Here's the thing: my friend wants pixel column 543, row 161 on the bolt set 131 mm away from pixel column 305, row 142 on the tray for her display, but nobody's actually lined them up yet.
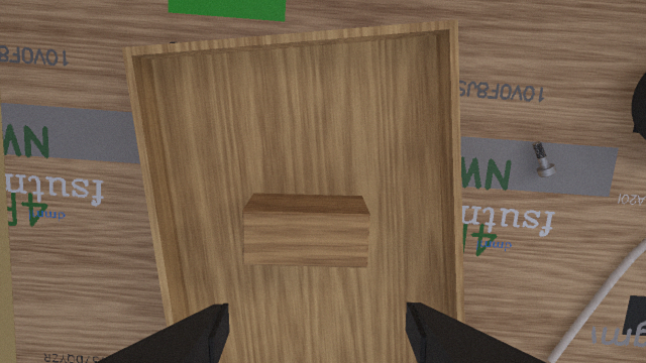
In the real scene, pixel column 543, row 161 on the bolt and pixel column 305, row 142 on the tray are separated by 158 mm, point to point.
